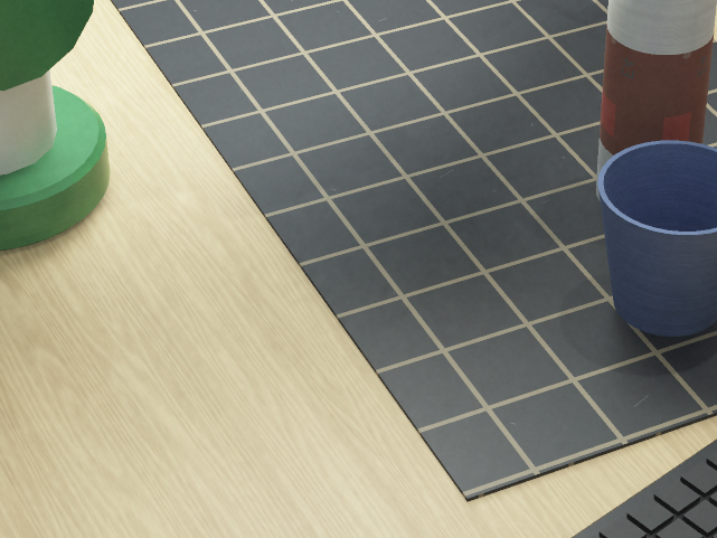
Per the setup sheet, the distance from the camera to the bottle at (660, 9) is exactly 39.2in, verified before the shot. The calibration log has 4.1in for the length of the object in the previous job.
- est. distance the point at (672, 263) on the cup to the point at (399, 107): 9.8in
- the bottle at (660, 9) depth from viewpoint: 39.2in
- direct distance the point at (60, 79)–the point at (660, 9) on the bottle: 14.5in
